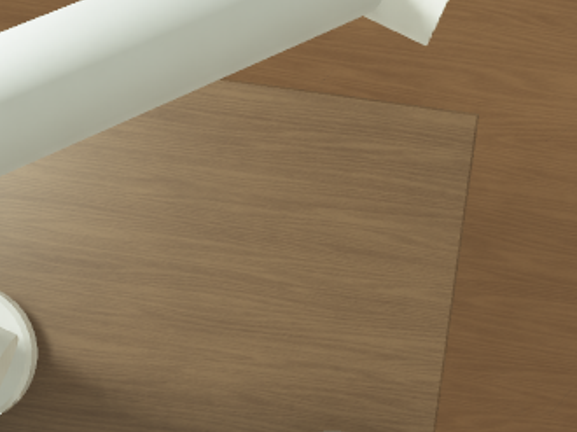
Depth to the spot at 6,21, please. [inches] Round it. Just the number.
99
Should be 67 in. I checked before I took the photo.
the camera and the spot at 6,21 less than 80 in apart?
yes
